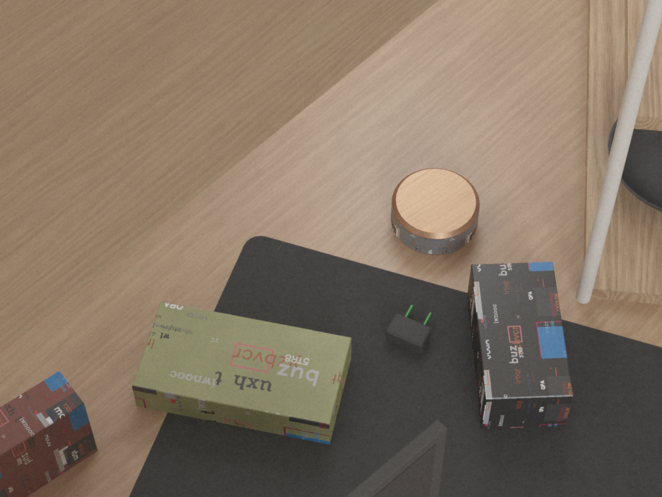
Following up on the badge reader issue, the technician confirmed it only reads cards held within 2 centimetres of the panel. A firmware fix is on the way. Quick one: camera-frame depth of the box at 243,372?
about 133 centimetres
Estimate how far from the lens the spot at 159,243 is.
about 145 centimetres
